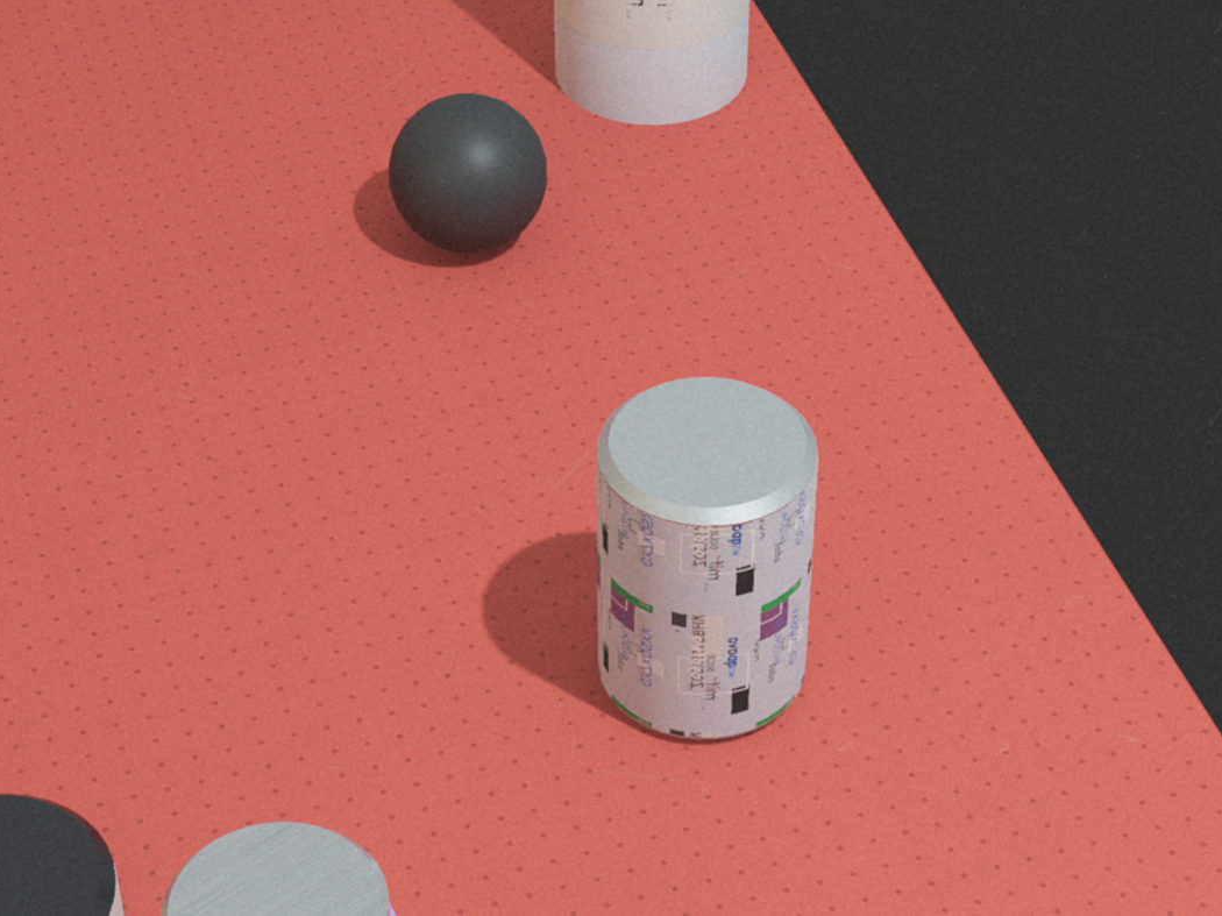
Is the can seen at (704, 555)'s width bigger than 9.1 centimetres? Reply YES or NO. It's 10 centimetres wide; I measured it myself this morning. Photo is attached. YES
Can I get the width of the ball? 9 centimetres
